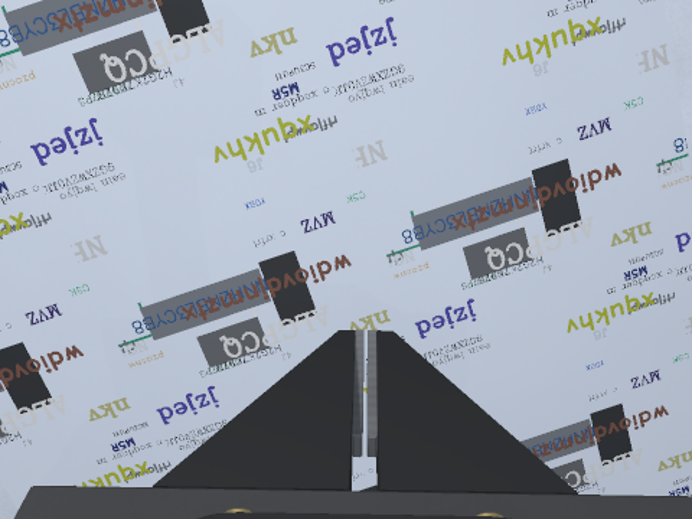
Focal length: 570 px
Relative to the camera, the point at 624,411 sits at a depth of 169 millimeters.
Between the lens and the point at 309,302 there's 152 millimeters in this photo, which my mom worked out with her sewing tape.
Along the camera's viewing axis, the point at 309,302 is 152 millimeters out.
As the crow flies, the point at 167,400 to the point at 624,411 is 132 millimeters.
